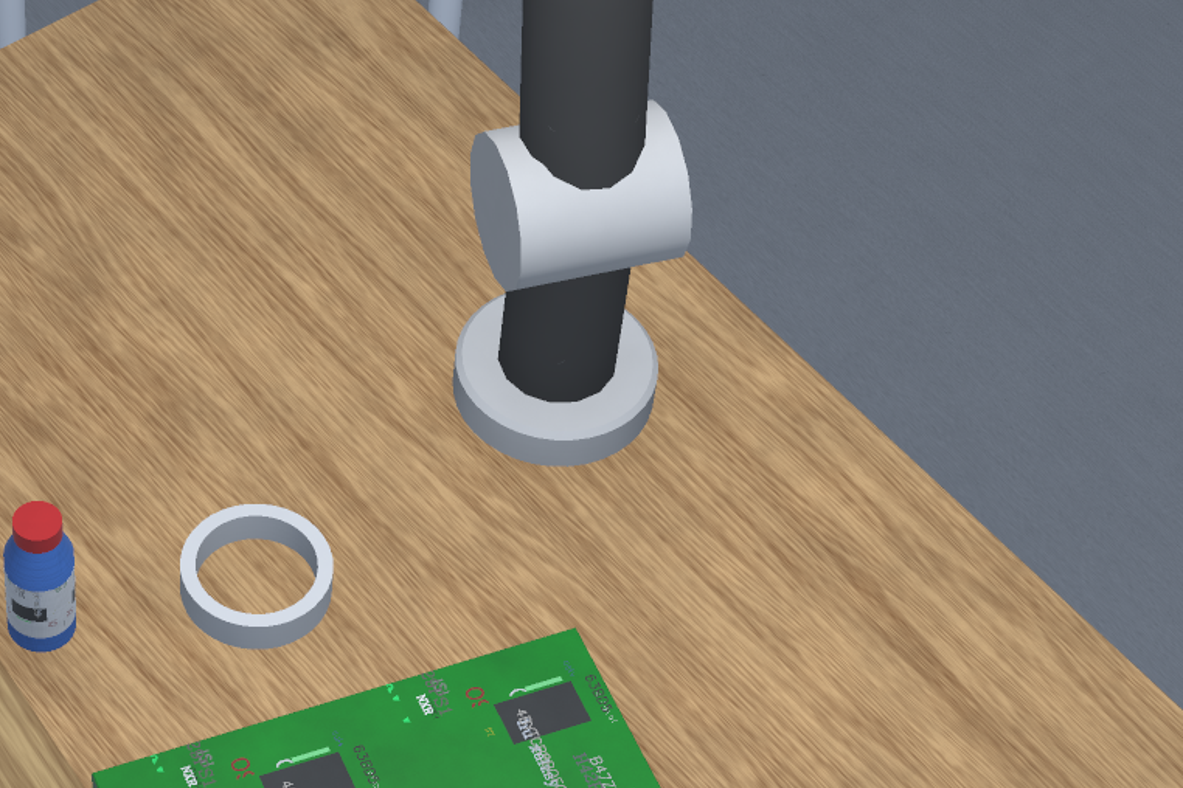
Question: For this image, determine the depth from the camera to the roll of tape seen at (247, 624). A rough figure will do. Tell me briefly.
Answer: 2.1 m.

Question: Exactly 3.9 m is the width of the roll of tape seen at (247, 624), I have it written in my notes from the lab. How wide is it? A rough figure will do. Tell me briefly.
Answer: 3.9 m can't be right. It looks like about 0.1 m.

